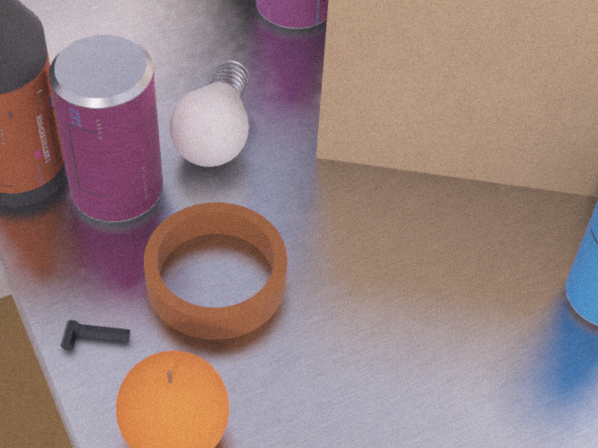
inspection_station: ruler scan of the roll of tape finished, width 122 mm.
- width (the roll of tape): 122 mm
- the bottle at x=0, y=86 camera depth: 906 mm
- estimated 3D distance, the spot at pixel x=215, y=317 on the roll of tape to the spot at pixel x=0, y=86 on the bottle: 265 mm
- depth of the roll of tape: 899 mm
